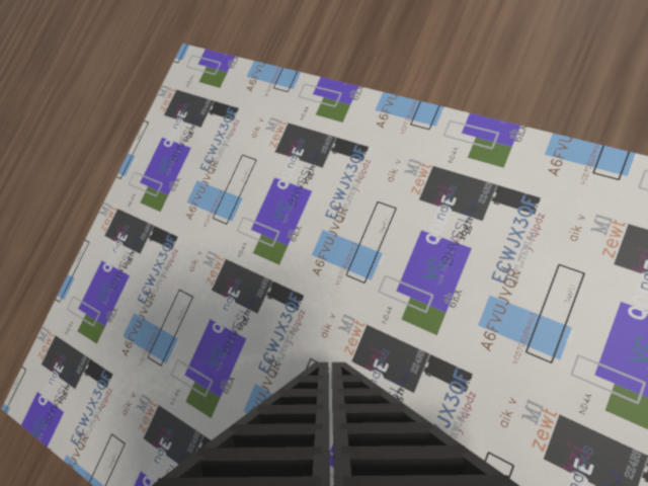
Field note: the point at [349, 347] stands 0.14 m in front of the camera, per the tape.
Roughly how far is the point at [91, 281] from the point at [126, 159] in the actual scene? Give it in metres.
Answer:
0.066
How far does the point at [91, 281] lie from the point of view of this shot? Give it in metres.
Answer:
0.178
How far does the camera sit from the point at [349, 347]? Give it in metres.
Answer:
0.14
